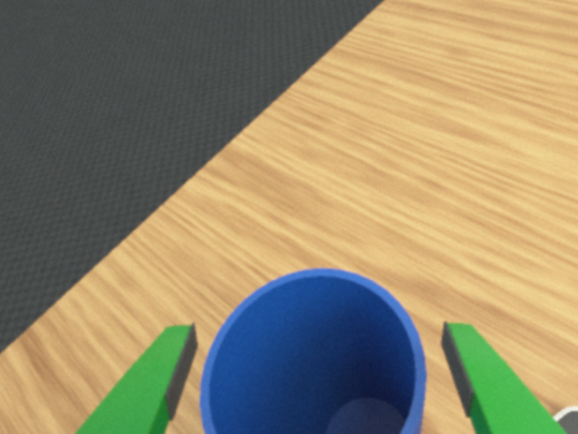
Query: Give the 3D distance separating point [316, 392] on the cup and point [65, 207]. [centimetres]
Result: 155.1
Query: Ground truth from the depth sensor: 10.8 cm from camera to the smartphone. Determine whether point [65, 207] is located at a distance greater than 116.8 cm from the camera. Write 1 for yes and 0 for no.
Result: 1
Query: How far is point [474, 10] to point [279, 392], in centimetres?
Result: 37.1
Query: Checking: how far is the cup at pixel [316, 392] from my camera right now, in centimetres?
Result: 21.5
